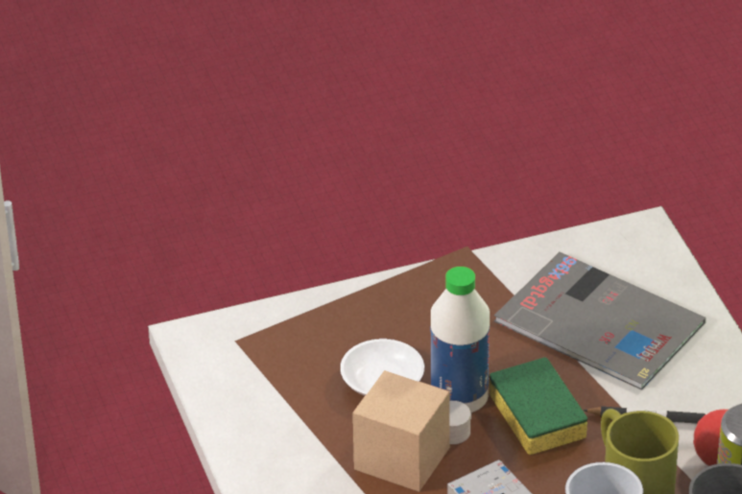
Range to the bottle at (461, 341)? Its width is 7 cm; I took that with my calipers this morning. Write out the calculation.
Physical size ≈ 7.0 cm (from the question)
Endpoints: (431, 339), (489, 339)
Size in pixels = 489 - 431 = 58 px
Focal length ≈ 3100 px
Depth = focal length · physical size / size in pixels = 3100 · 7.0 / 58 = 374.1 cm
